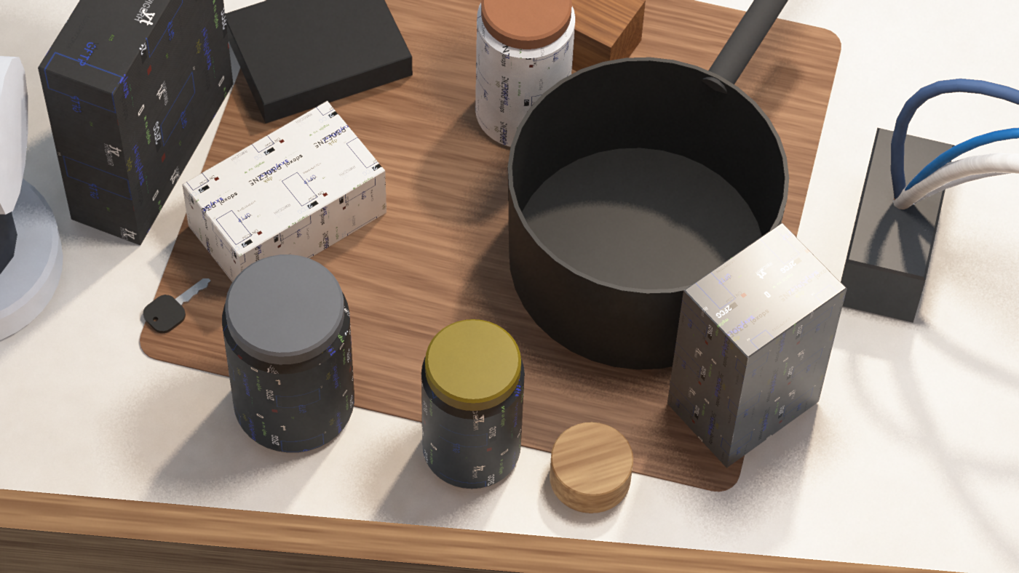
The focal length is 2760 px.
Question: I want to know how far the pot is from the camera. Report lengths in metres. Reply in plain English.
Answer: Estimated at 2.08m.

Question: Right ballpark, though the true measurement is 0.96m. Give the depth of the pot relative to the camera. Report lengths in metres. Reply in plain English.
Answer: 0.96m from the camera.

